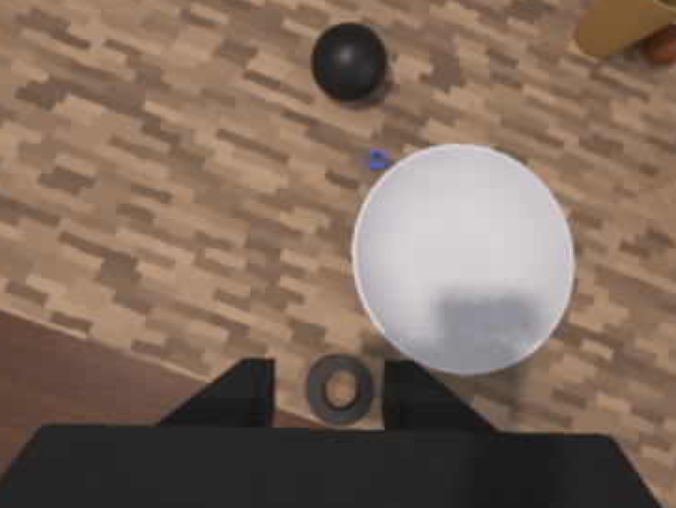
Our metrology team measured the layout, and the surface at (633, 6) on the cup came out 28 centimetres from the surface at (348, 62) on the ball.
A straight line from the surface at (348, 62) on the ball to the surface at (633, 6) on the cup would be 28 centimetres long.
